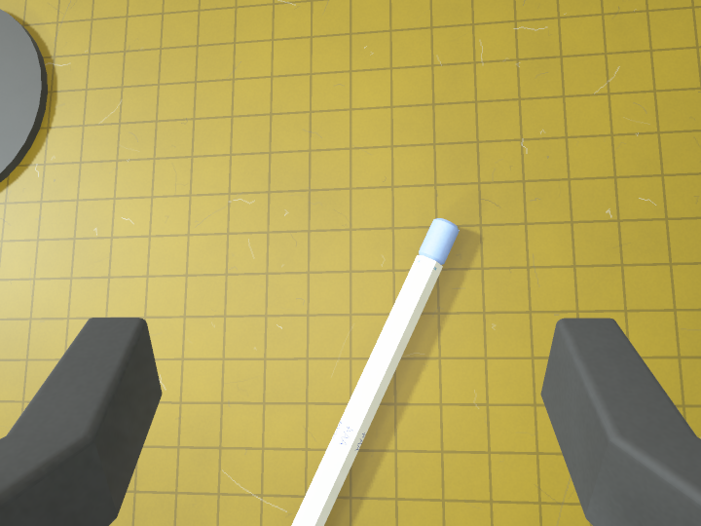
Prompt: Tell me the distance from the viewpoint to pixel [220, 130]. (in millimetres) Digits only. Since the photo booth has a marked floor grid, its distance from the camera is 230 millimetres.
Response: 230

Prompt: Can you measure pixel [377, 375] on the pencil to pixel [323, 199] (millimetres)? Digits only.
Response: 64

